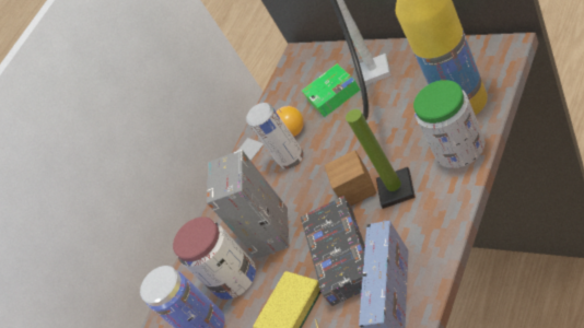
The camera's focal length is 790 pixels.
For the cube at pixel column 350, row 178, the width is 0.2 feet.
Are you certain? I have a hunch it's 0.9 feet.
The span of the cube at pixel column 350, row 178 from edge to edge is 0.2 feet.
